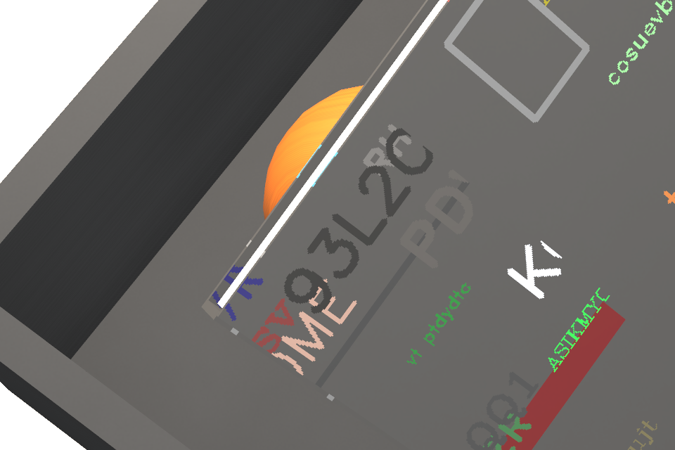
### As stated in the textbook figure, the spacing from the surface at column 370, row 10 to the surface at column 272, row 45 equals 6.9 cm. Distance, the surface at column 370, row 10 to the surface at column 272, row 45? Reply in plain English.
Straight line: 6.9 cm.

